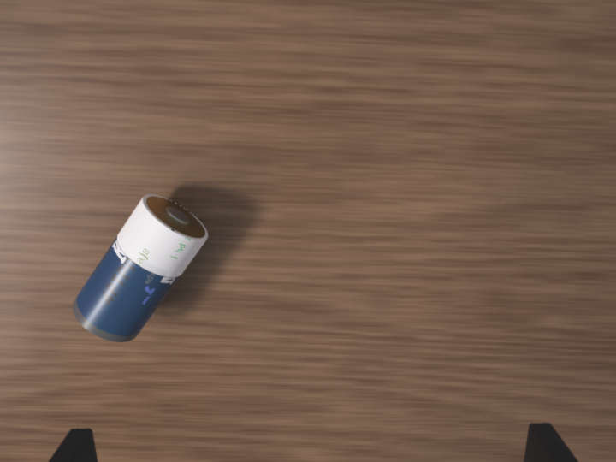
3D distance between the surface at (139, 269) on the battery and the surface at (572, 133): 20.7cm
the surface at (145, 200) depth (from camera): 20.2cm
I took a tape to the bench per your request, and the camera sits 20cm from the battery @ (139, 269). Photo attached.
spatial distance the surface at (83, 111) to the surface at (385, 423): 22.5cm
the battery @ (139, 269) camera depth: 20cm
